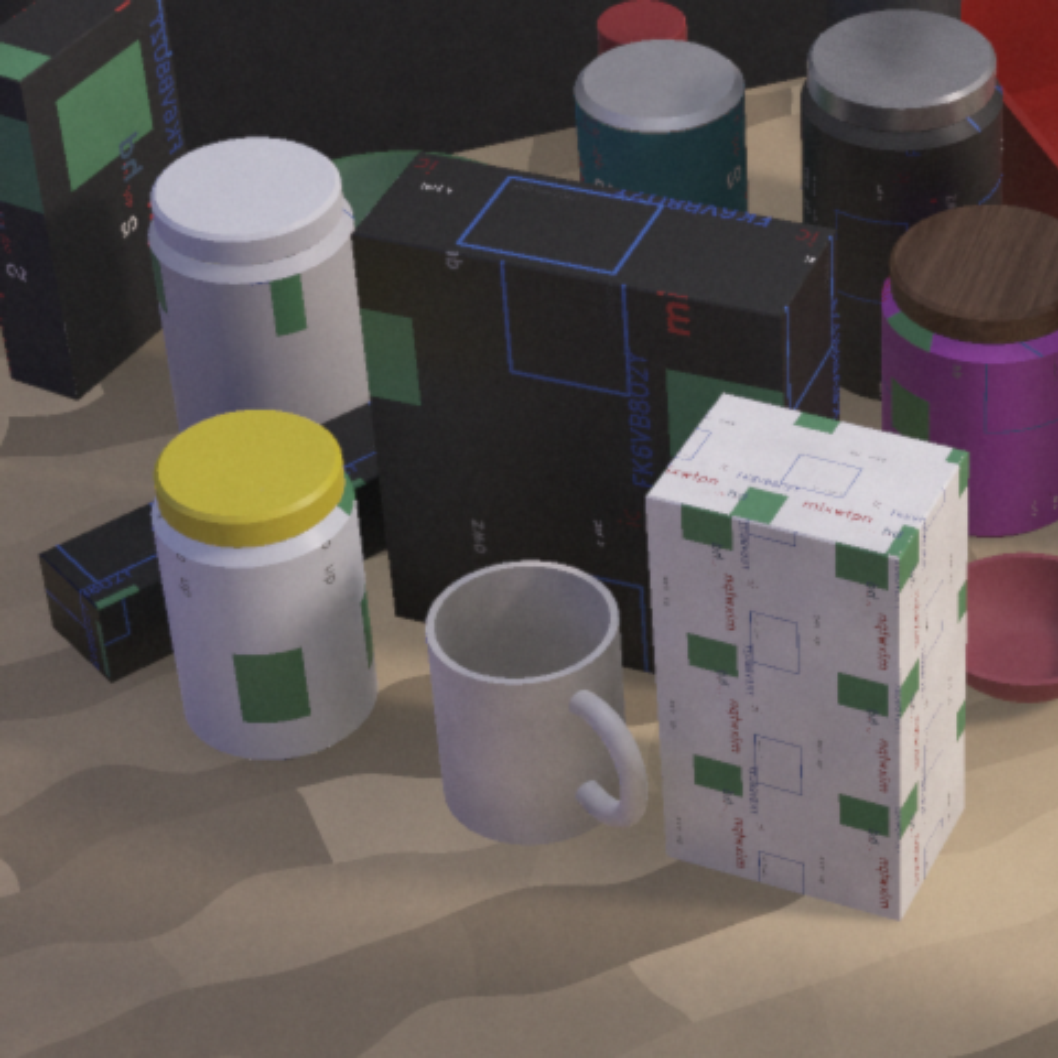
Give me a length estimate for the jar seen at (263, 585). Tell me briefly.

It comes to about 13 cm.

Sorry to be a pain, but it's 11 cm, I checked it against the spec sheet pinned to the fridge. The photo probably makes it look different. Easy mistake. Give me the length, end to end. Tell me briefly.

11 cm.

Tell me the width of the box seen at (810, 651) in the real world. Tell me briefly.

9 cm

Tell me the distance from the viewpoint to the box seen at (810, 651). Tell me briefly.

The depth is 101 cm.

